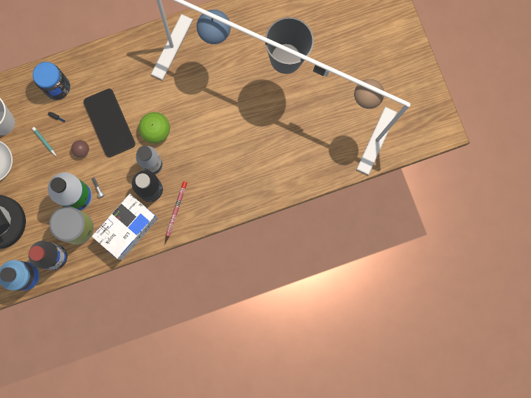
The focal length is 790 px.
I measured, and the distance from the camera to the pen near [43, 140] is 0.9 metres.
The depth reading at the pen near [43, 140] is 0.9 metres.
